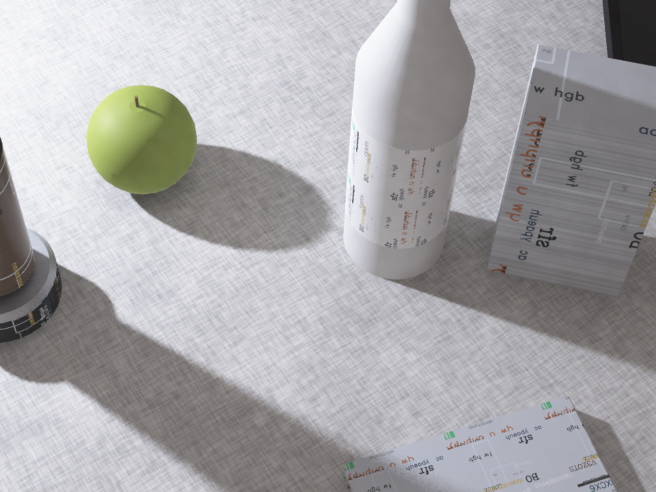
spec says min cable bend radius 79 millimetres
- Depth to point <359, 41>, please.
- Its depth is about 1064 millimetres.
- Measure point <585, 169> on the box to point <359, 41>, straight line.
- Roughly 310 millimetres.
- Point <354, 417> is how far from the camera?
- 861 millimetres or so.
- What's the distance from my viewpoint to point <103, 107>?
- 923 millimetres from the camera.
